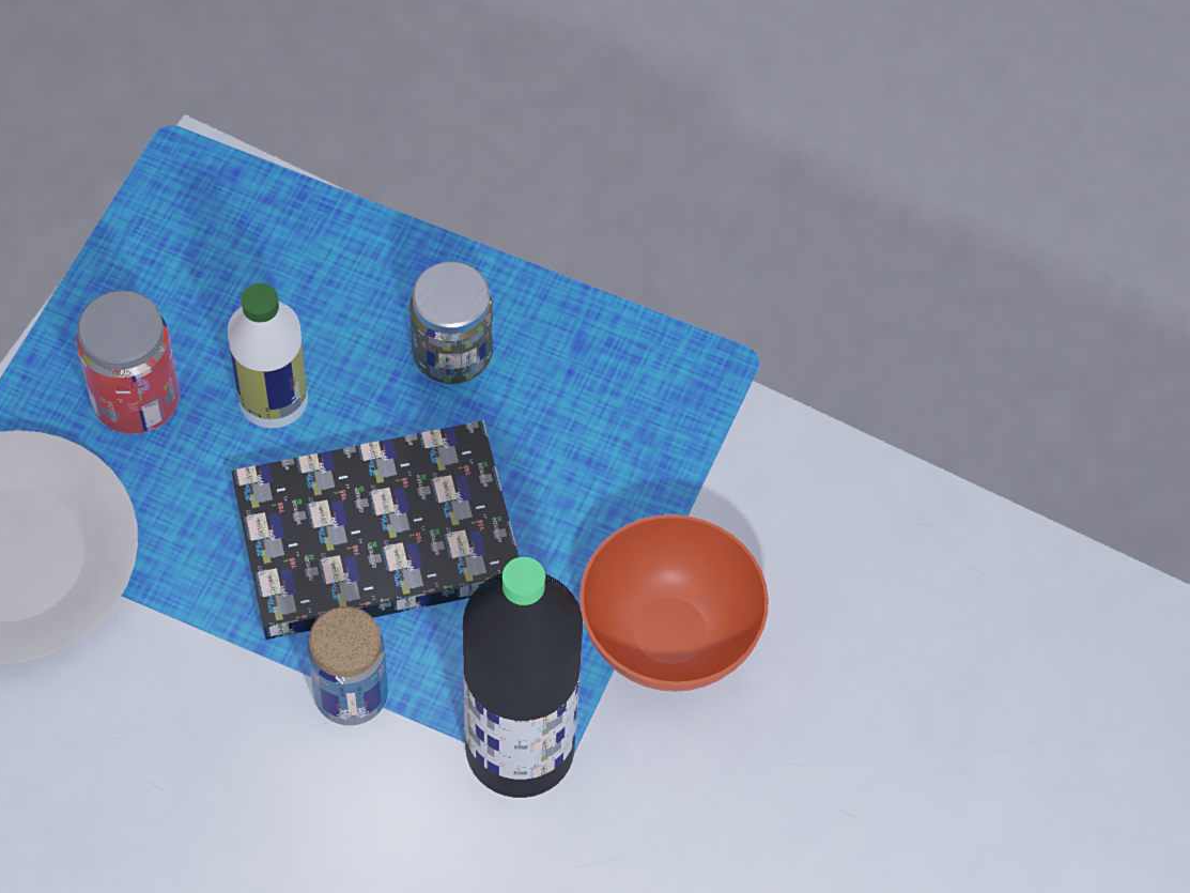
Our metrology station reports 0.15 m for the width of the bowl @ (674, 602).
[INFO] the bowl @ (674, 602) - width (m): 0.15
